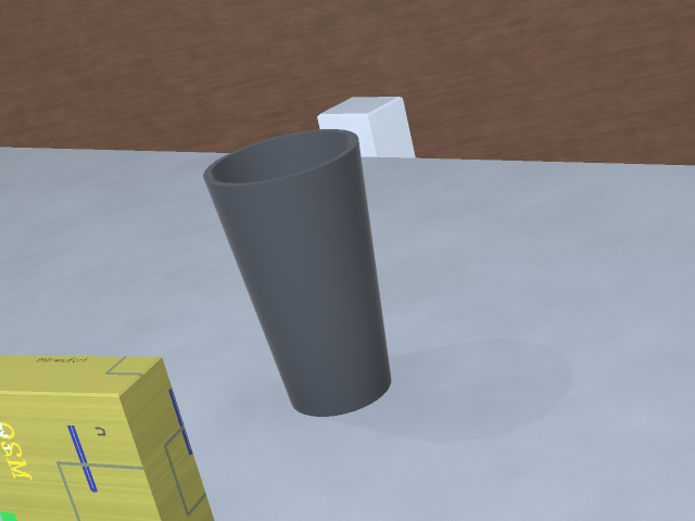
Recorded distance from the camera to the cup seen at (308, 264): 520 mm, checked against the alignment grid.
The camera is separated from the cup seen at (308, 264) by 520 mm.
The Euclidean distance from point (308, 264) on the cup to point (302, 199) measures 32 mm.
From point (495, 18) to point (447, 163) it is 2793 mm.
